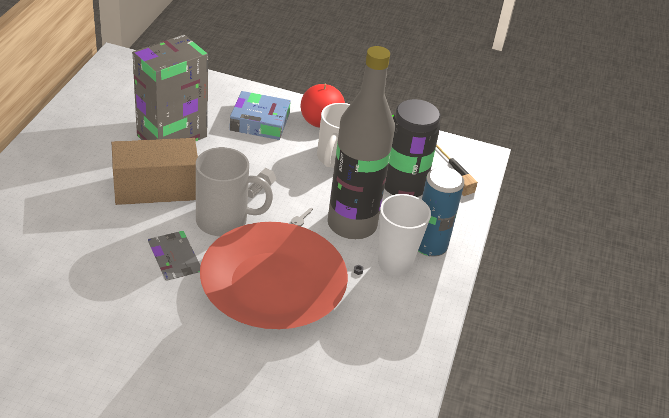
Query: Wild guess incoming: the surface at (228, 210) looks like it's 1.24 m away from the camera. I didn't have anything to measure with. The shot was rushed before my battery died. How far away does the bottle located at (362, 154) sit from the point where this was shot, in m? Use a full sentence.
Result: The scene depth at the bottle located at (362, 154) is 1.27 m.
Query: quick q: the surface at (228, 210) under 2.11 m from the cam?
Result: yep
